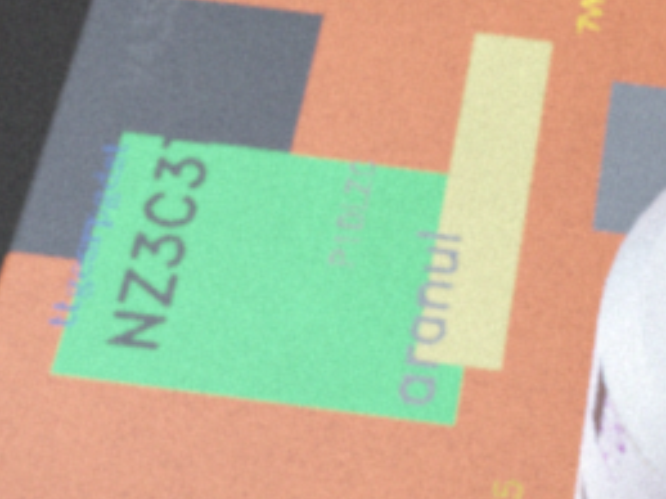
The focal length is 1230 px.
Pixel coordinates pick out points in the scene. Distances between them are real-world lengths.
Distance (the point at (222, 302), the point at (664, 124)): 12 cm
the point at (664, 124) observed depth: 30 cm
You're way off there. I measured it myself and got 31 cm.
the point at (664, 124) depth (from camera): 31 cm
